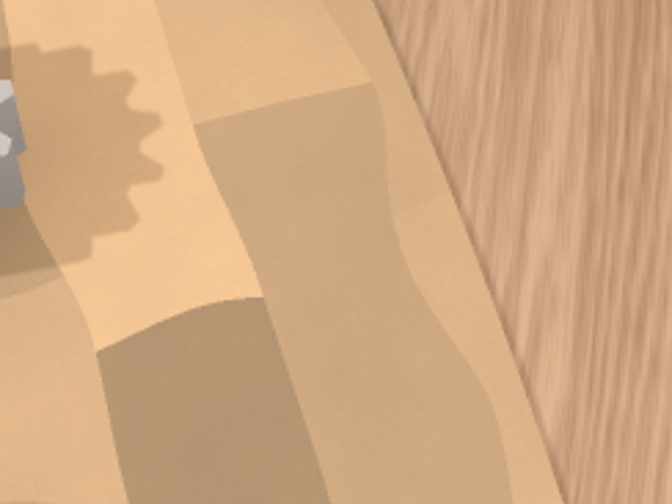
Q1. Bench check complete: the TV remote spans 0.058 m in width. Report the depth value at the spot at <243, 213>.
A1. 0.164 m.

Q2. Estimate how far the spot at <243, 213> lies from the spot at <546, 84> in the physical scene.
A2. 0.073 m.

